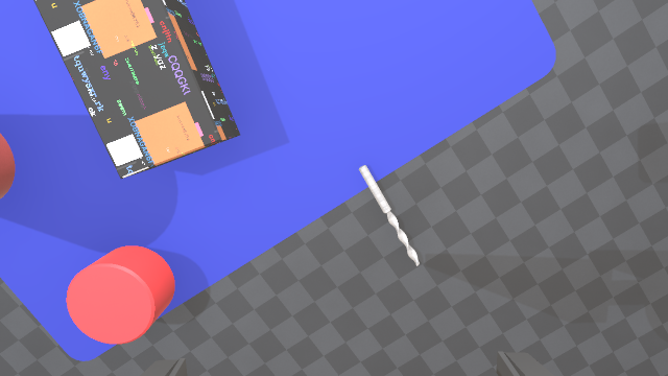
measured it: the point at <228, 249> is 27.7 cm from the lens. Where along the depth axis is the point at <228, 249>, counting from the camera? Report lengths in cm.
27.7 cm
